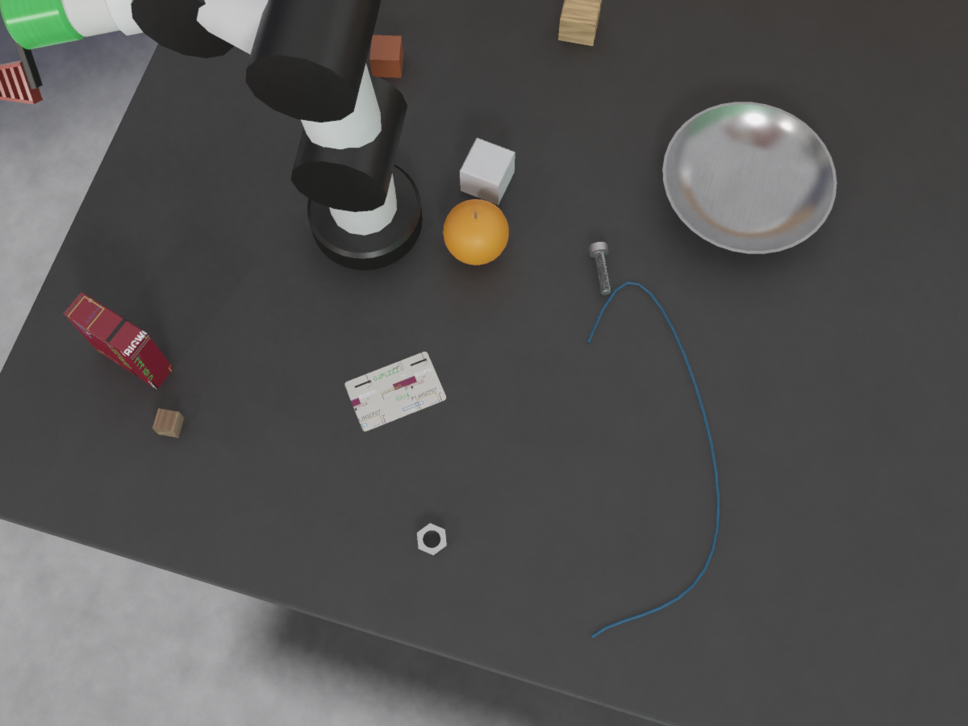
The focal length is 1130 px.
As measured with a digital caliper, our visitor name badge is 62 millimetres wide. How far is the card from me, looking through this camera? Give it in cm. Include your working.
True span ≈ 5.3 cm
Edges: (385, 366), (405, 415)
Apparent span = sqrt((405 - 385)^2 + (415 - 366)^2) = 53 px
Depth = focal length * true span / apparent span = 1130 * 5.3 / 53 = 113.0 cm
